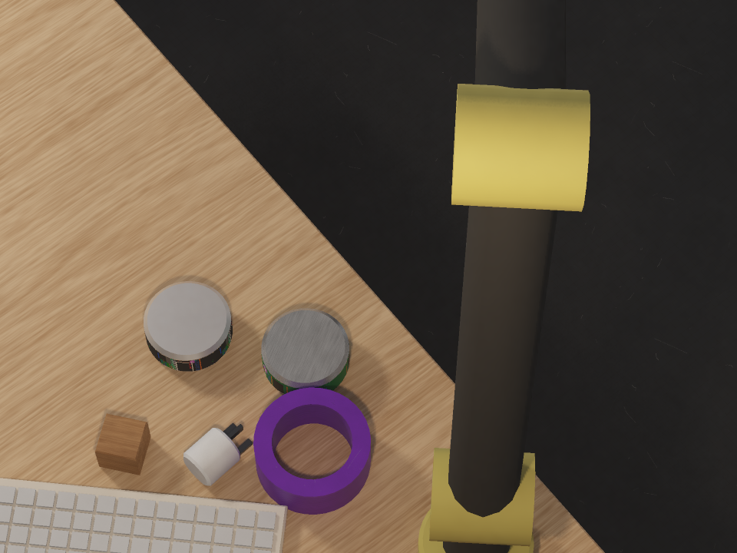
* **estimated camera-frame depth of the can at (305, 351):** 219 cm
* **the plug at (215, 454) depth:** 214 cm
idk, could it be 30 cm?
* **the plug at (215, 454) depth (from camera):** 214 cm
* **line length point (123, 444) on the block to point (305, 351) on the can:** 20 cm
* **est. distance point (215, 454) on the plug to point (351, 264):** 102 cm
